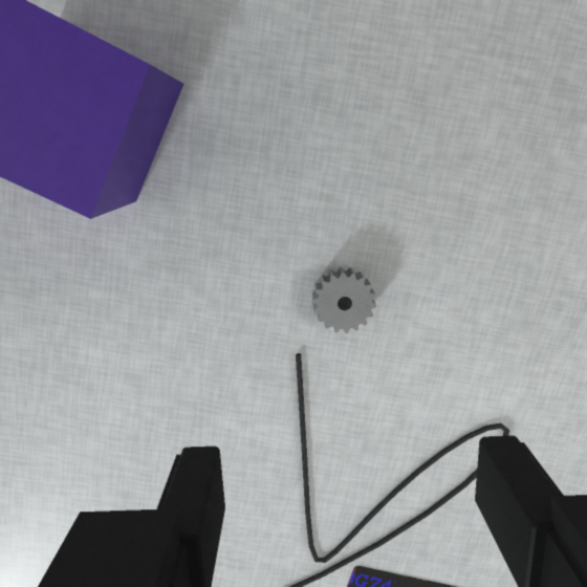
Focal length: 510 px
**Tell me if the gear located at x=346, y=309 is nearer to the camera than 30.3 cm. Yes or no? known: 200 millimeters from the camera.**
Yes.

